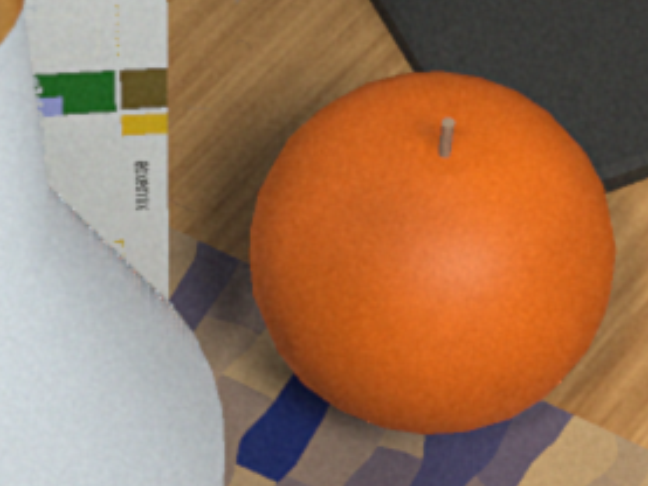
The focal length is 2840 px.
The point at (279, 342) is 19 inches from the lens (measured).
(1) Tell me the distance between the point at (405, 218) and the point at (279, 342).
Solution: 1.4 inches
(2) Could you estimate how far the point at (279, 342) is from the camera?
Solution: 19 inches
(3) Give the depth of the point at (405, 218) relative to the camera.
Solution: 18.2 inches
